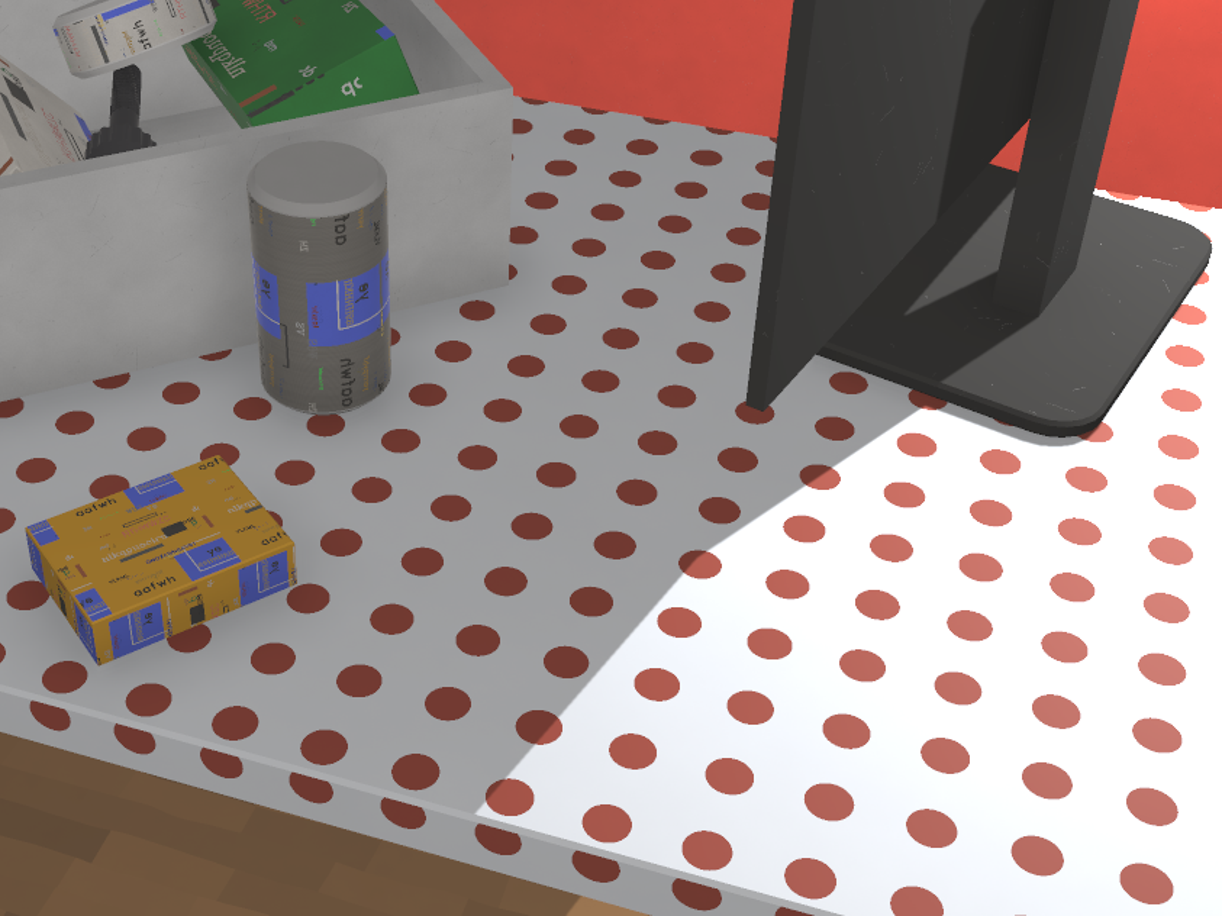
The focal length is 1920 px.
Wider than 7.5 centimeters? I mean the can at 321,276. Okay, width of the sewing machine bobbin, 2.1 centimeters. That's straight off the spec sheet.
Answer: Nope
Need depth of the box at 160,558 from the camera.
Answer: 82.7 centimeters
